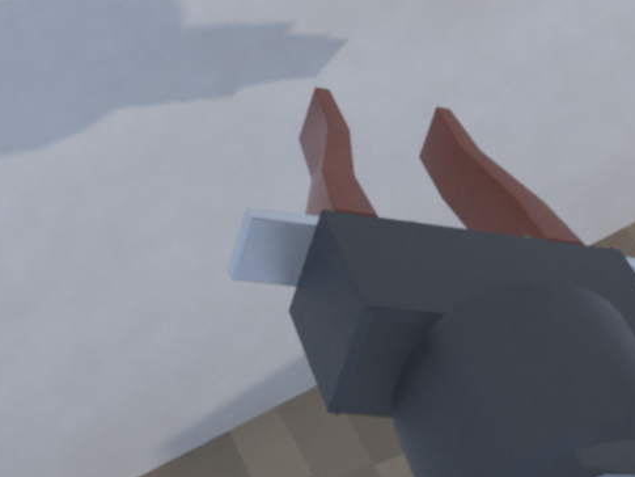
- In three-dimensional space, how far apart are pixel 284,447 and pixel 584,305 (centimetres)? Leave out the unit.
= 48.1
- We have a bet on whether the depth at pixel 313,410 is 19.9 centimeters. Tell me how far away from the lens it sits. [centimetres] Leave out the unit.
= 92
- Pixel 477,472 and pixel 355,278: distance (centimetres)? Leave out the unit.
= 6.8
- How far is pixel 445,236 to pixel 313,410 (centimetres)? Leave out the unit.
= 43.7
